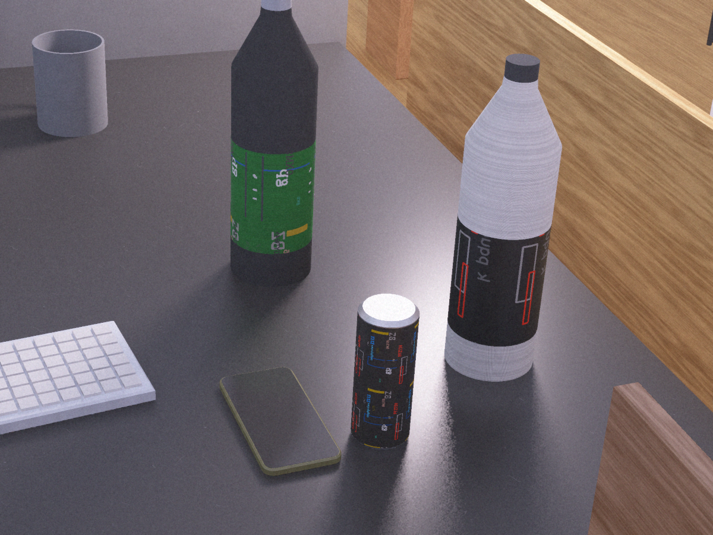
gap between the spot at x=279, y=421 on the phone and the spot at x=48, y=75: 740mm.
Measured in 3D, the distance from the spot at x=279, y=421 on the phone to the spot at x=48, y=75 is 740mm.
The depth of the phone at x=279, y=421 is 1248mm.
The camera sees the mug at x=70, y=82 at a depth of 1771mm.
